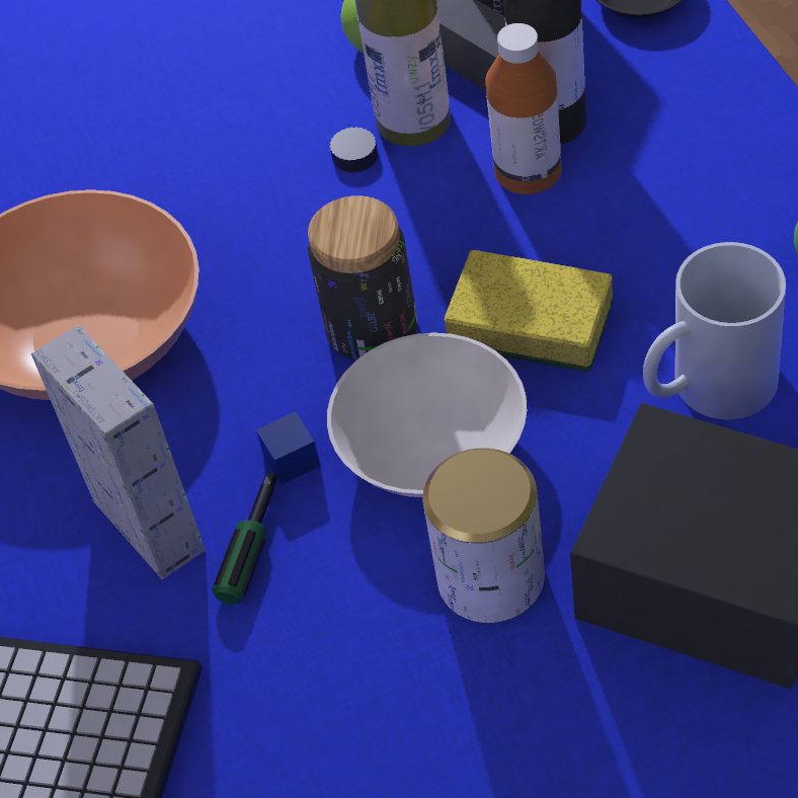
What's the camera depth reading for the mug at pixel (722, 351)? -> 135 centimeters
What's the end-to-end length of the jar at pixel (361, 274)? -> 11 centimeters
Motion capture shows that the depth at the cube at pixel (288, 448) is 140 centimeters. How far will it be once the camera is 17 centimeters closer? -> 123 centimeters
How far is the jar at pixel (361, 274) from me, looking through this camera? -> 140 centimeters
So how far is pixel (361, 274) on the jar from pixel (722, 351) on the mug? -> 27 centimeters
